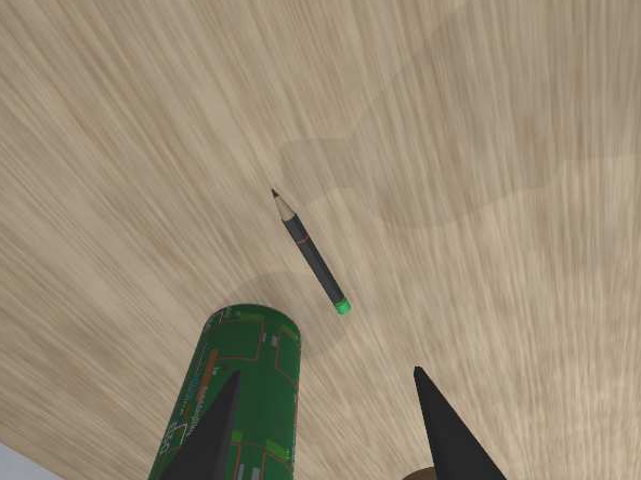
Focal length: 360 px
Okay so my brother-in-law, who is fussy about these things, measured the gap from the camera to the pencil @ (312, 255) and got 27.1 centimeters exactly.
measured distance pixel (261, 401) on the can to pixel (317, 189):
14.8 centimeters
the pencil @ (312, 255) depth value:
27.1 centimeters
